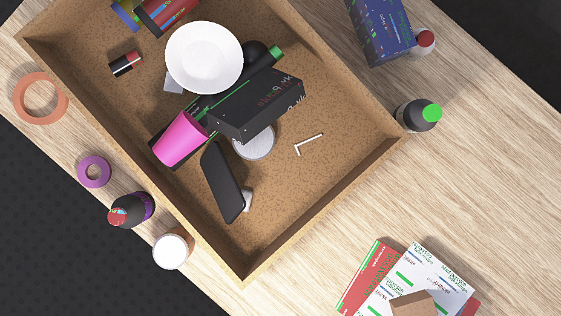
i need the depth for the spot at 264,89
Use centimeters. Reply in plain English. Maybe 131 centimeters.
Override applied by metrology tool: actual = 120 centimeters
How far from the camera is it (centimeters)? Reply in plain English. That's 120 centimeters.
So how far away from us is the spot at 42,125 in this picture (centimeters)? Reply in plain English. 131 centimeters.
